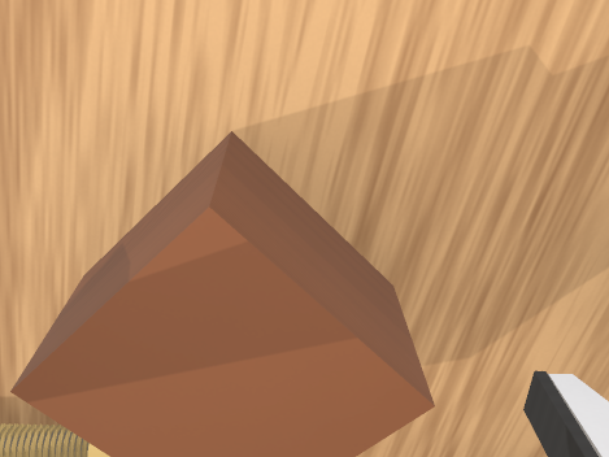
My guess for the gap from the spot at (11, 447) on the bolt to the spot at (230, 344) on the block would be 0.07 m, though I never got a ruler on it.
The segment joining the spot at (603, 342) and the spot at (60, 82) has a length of 0.14 m.
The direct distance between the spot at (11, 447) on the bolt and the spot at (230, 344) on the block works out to 0.08 m.
